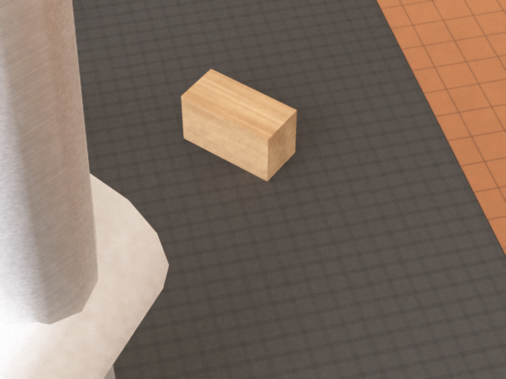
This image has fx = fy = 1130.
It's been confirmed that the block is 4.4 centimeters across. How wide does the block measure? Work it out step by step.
Physical size = 4.4 cm, as given
Answer: 4.4 cm
